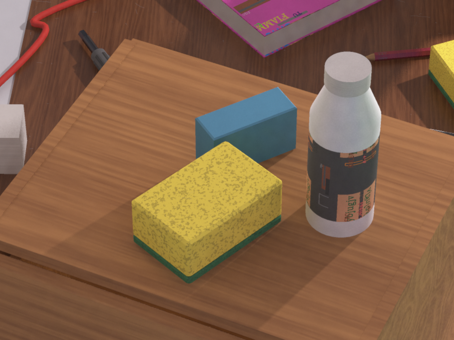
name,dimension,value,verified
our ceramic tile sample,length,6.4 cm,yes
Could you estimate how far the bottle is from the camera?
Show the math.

Physical size ~ 4.6 cm
Edge pixels: (308, 142), (378, 146)
Size in pixels = sqrt((378 - 308)**2 + (146 - 142)**2) = 70 px
Focal length ~ 1860 px
Depth = focal length * physical size / size in pixels = 1860 * 4.6 / 70 = 122.2 cm
